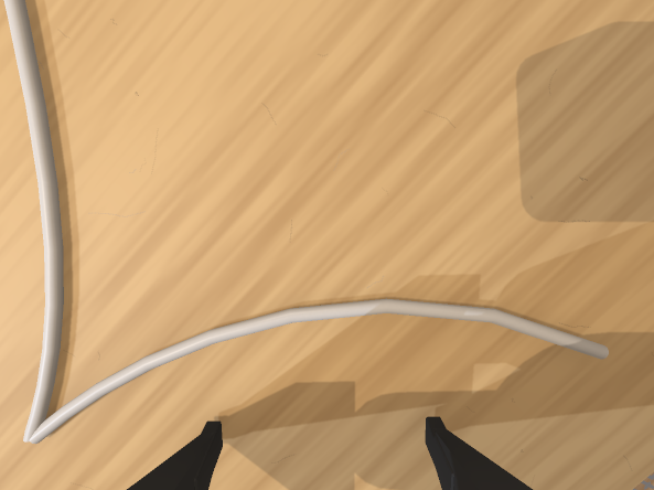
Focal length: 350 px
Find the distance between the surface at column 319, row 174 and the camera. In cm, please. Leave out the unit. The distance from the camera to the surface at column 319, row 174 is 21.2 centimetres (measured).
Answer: 21.2
